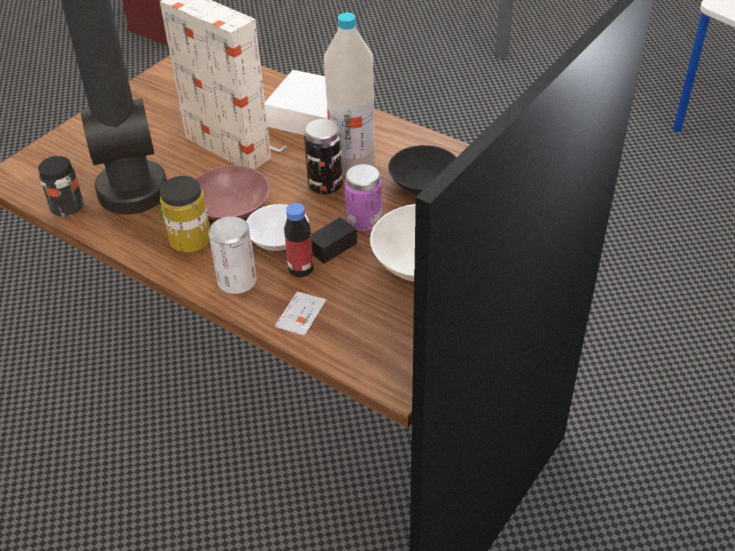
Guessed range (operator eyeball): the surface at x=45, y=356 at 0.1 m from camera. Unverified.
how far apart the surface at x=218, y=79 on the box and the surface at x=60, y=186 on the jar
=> 0.34 m
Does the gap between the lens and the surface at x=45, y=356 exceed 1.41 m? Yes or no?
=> yes
